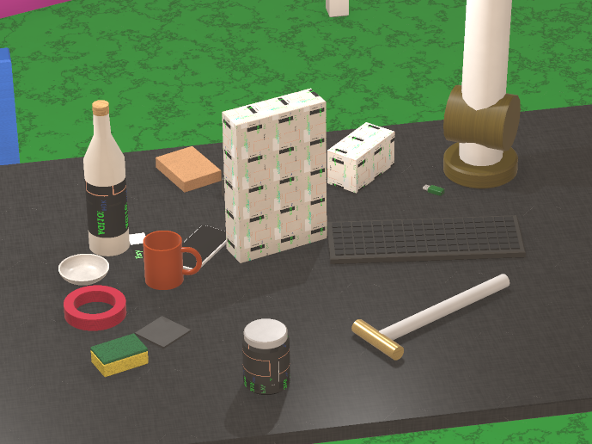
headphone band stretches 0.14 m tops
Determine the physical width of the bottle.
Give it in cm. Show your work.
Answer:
Depth ≈ 449.7 cm
Edge pixels: (84, 179), (124, 176)
Apparent span = √((124 - 84)² + (179 - 176)²) = 40 px
Focal length ≈ 2460 px
Actual span = depth · apparent span / focal length = 449.7 · 40 / 2460 = 7.3 cm
